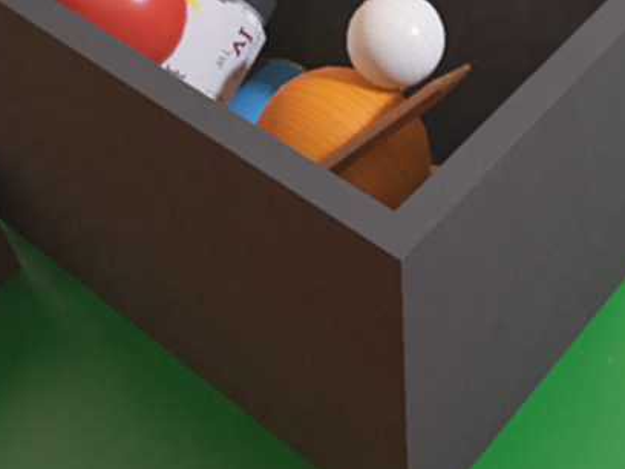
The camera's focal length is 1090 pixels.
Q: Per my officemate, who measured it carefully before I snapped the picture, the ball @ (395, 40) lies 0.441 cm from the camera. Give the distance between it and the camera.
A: That 0.441 cm doesn't fit this picture. I'd estimate 0.441 metres.
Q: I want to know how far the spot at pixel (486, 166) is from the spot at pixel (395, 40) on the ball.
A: 0.121 metres
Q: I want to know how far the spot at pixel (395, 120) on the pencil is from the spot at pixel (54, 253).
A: 0.237 metres
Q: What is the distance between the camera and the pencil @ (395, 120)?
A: 0.44 metres
